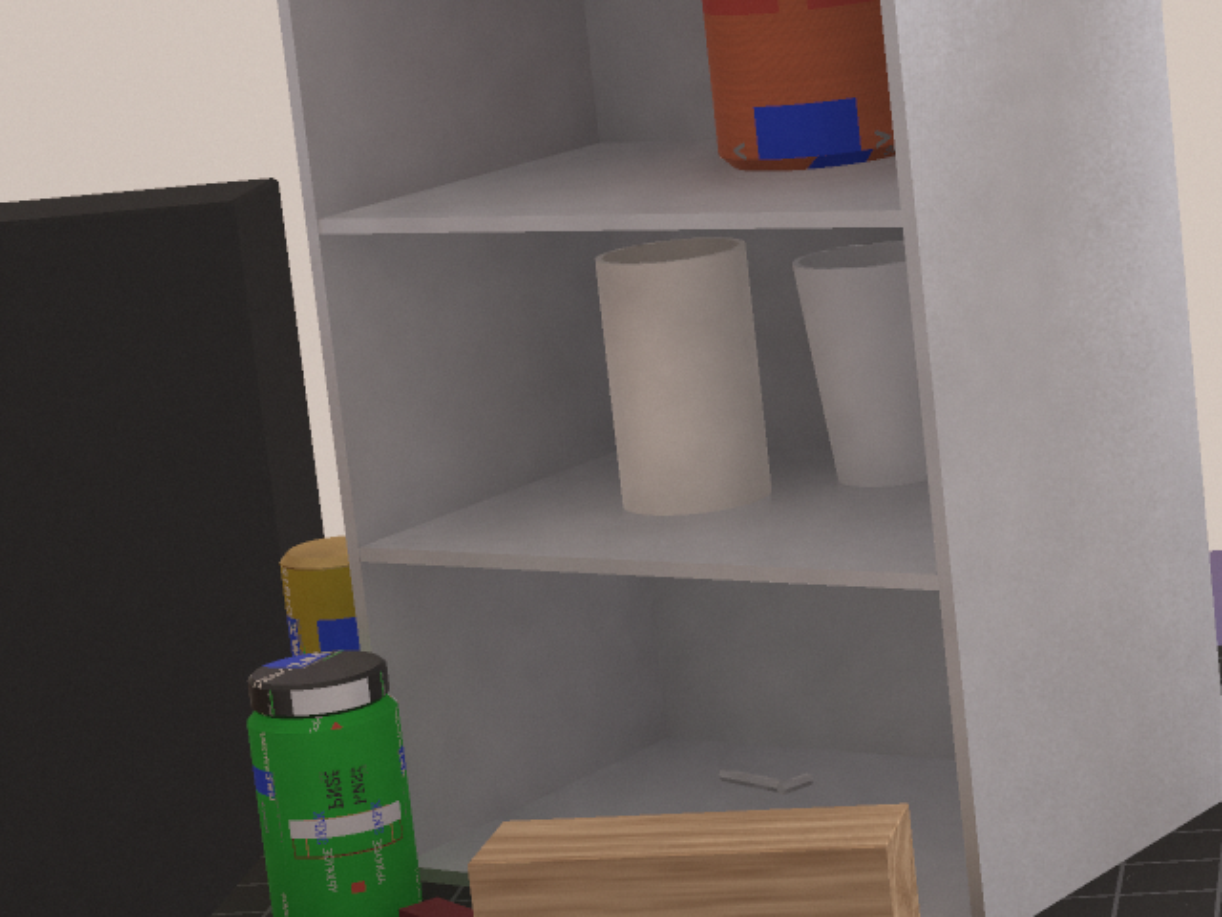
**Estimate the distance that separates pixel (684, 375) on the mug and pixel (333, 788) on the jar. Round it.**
24 cm.

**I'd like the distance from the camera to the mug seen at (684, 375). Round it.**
177 cm.

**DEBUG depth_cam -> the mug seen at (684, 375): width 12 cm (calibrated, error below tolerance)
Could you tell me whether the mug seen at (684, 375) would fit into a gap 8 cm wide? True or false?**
False.

